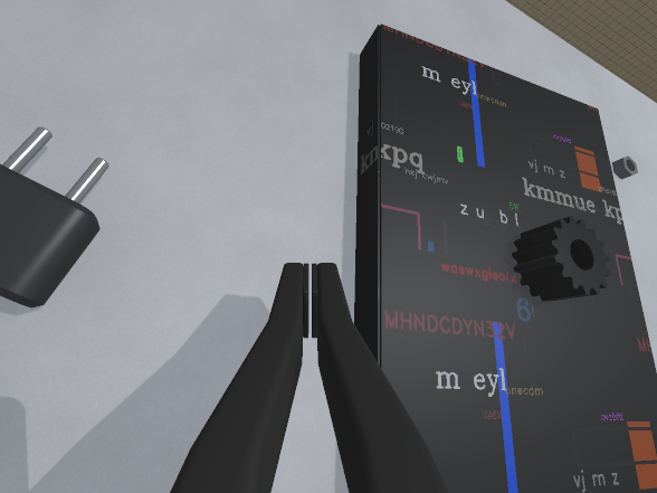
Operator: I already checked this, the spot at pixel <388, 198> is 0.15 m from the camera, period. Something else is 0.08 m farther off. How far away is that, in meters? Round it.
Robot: 0.23 m
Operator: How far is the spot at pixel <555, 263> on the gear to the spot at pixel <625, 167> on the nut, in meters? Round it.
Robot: 0.16 m
